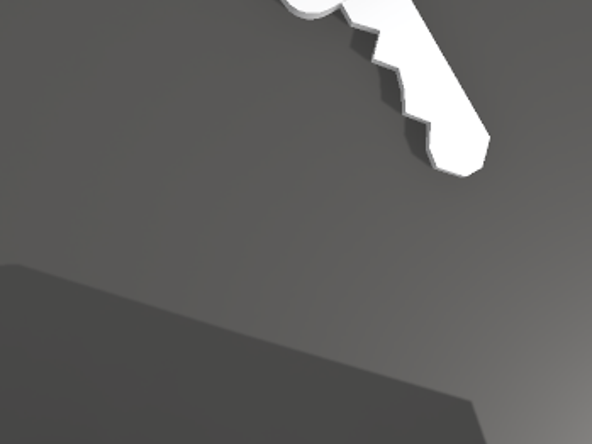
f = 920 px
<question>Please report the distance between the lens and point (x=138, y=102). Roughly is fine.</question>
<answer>12 cm or so.</answer>
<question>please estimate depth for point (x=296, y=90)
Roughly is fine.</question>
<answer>It's about 13 cm away.</answer>
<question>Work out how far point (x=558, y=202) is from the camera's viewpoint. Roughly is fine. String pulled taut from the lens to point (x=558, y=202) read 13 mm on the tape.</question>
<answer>That 13 mm doesn't fit this picture. I'd estimate 13 cm.</answer>
